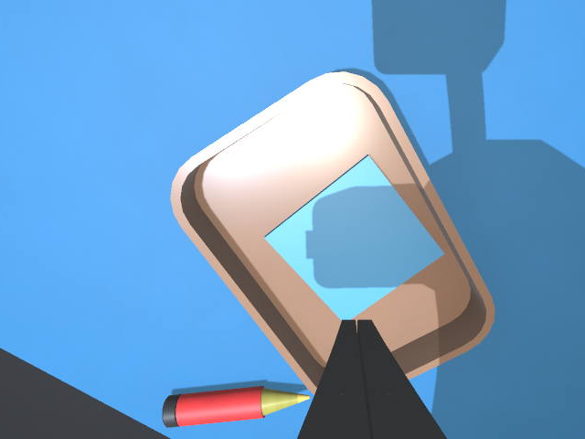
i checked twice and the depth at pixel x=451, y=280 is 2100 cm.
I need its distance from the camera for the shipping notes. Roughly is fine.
Roughly 22 cm. The 2100 cm figure must have the wrong number or unit.

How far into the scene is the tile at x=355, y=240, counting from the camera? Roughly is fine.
approx. 21 cm

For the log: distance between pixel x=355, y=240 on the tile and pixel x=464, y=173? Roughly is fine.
approx. 7 cm

